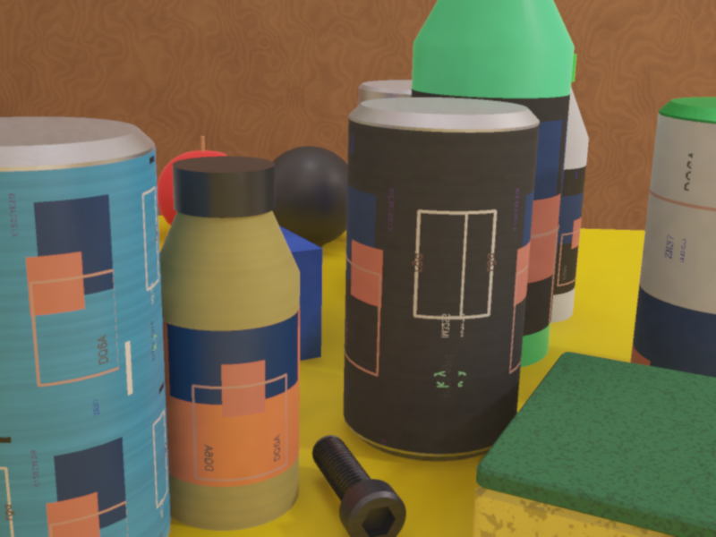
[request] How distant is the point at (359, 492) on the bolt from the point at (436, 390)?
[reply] Approximately 2 in.
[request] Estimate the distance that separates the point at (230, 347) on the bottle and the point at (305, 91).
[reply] Approximately 27 in.
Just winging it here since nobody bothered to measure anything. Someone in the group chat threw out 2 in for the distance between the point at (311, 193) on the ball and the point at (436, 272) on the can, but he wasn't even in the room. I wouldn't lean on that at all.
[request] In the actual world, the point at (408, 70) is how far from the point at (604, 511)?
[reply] Approximately 28 in.
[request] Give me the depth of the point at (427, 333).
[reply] Approximately 12 in.
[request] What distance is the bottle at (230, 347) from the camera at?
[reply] Approximately 10 in.
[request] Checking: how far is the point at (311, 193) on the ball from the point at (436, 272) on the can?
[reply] Approximately 11 in.
